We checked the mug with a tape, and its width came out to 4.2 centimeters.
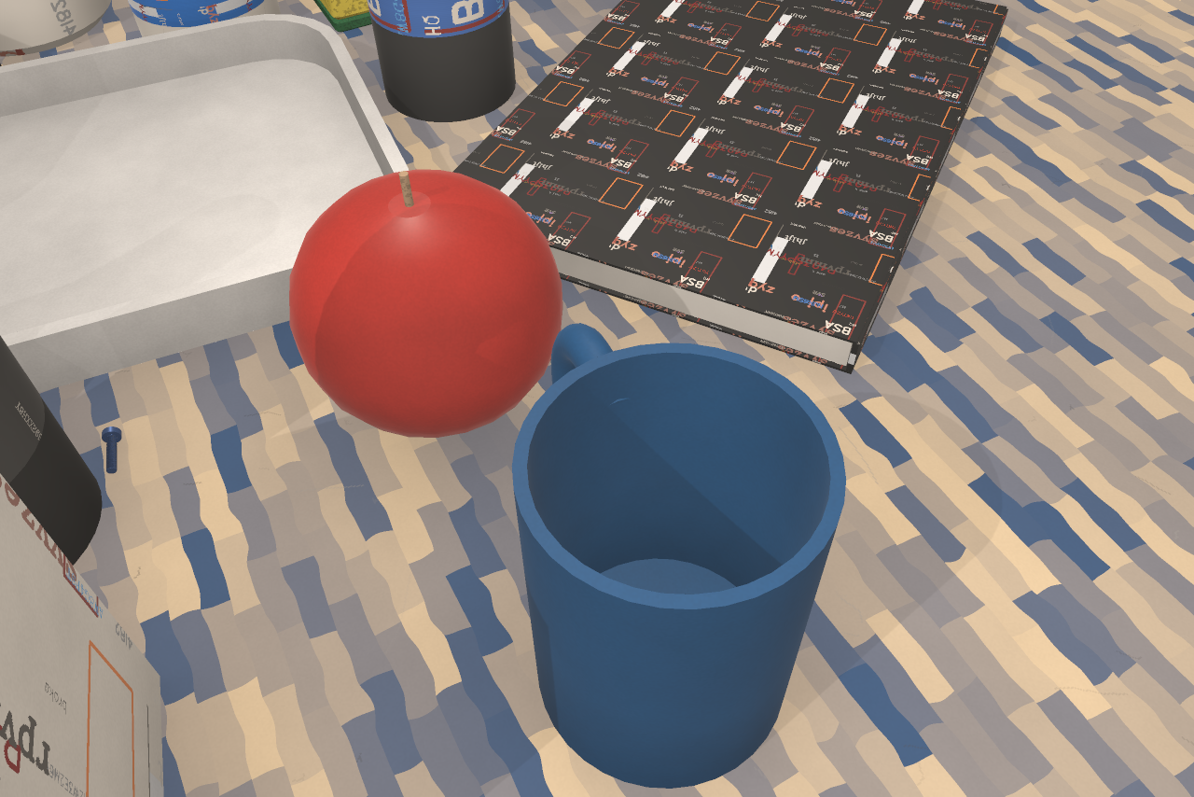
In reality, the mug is 4.2 centimeters wide.
